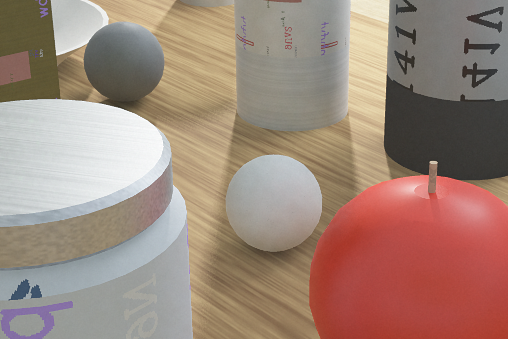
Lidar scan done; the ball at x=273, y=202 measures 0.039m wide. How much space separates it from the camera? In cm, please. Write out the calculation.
True size ≈ 3.9 cm, as given
Opposite edges: (225, 203), (321, 203)
Size in the image = 321 − 225 = 96 px
Focal length ≈ 1110 px
Depth = focal length × true size ÷ size in the image = 1110 × 3.9 ÷ 96 = 45.1 cm
